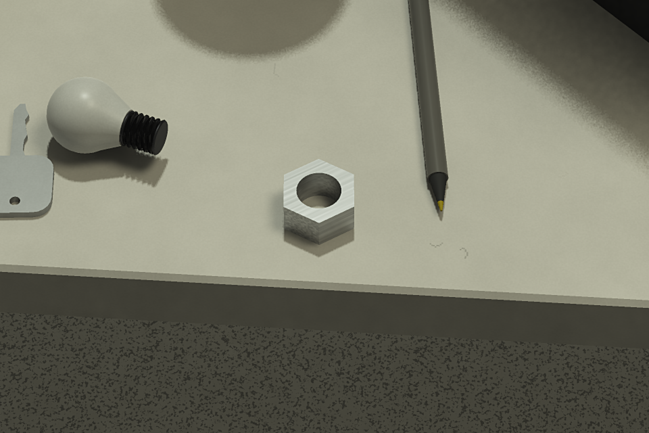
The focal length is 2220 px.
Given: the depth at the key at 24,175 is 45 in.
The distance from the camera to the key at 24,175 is 45 in.
